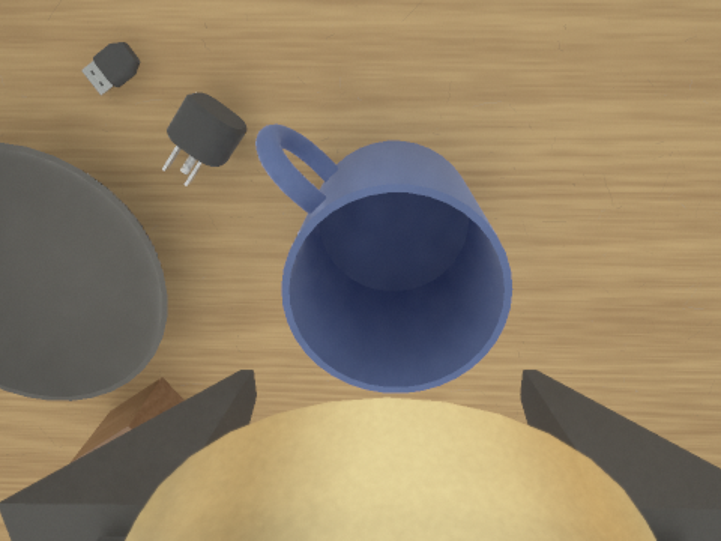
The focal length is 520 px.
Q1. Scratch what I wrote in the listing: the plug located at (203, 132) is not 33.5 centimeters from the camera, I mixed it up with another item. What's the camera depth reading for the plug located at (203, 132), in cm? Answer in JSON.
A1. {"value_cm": 24.8}

